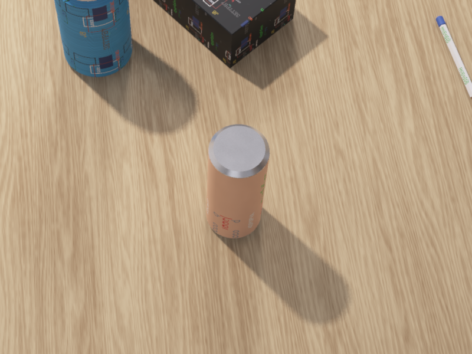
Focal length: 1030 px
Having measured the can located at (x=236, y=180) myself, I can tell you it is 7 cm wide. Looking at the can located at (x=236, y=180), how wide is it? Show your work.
True size ≈ 7.0 cm (from the question)
So the width is 7.0 cm.
